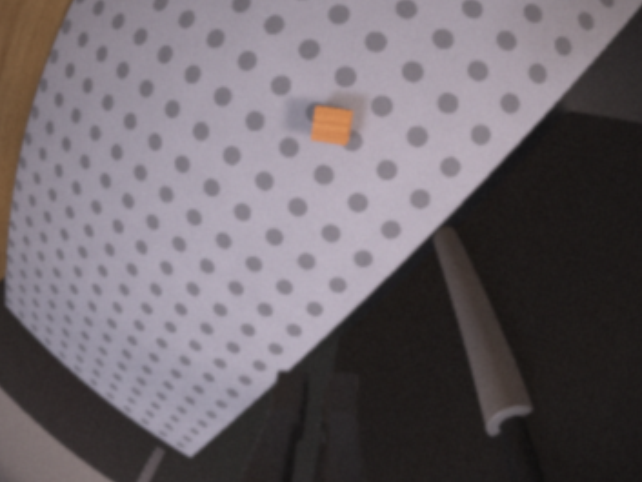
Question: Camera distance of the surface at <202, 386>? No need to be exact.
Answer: 0.56 meters

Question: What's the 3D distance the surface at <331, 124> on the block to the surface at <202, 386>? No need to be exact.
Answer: 0.49 meters

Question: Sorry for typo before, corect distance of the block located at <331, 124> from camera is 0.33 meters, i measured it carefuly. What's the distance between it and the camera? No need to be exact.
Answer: 0.33 meters

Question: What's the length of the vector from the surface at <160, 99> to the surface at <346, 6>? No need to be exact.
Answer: 0.24 meters

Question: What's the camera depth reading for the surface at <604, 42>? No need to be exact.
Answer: 0.26 meters

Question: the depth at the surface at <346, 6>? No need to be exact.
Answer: 0.31 meters

